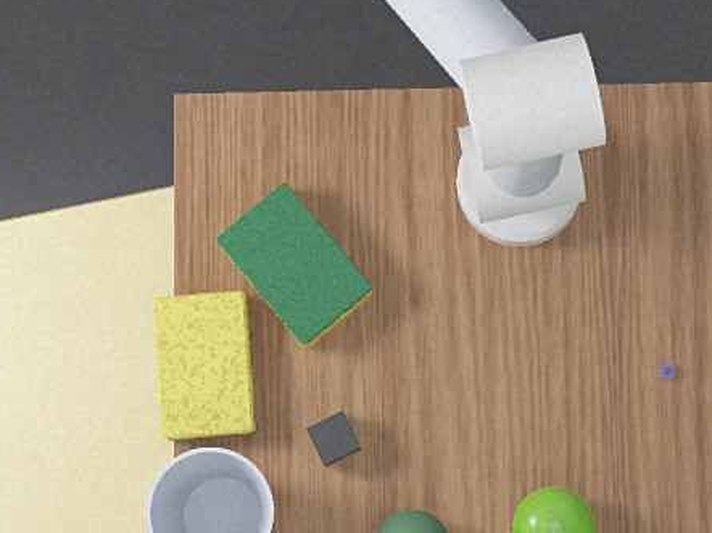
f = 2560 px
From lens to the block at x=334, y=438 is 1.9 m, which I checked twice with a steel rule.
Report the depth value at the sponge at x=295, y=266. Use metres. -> around 1.92 m
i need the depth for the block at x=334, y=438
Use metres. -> 1.9 m
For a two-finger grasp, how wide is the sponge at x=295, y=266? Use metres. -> around 0.07 m
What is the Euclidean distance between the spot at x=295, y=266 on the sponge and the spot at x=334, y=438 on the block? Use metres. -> around 0.13 m
